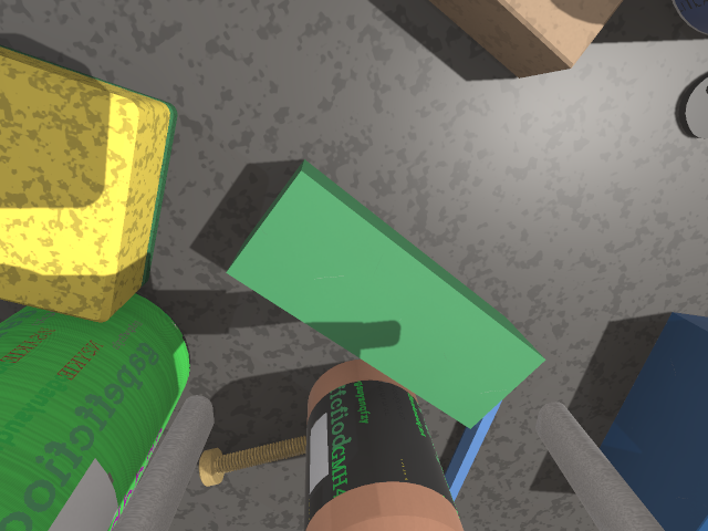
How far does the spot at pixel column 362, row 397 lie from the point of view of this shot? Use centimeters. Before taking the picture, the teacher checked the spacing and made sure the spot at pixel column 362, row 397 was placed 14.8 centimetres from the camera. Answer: 14.8
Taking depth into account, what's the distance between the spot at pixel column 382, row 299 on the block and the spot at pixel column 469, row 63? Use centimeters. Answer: 8.6
